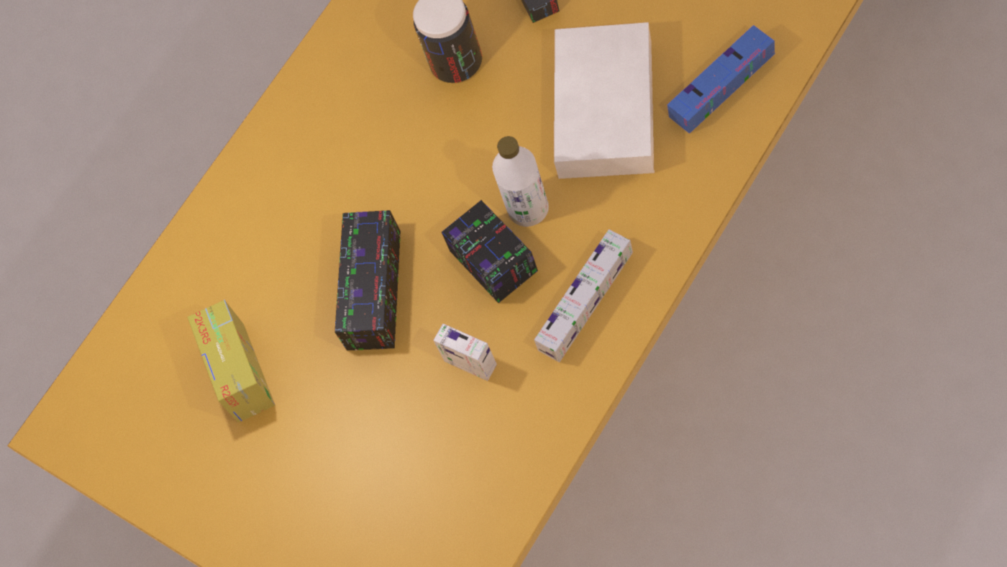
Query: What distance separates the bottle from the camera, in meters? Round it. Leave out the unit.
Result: 2.3
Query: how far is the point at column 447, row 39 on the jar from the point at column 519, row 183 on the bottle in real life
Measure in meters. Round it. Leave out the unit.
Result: 0.3
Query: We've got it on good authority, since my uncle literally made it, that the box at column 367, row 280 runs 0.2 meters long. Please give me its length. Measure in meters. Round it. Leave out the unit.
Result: 0.2
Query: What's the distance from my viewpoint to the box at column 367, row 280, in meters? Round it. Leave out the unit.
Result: 2.3
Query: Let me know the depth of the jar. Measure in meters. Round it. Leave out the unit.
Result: 2.4
